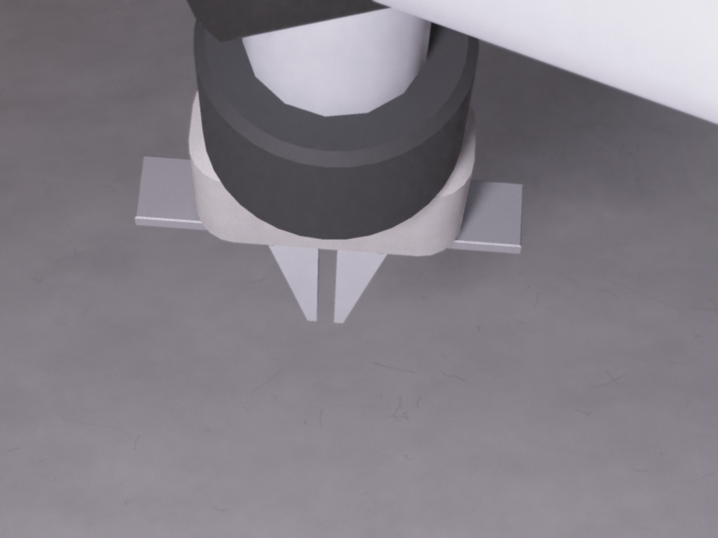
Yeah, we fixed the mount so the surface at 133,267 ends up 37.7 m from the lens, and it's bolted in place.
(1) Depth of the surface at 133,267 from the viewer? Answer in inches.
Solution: That 37.7 m doesn't fit this picture. I'd estimate 37.7 in.
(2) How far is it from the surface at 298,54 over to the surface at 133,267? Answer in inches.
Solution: Roughly 21.4 in in a straight line.
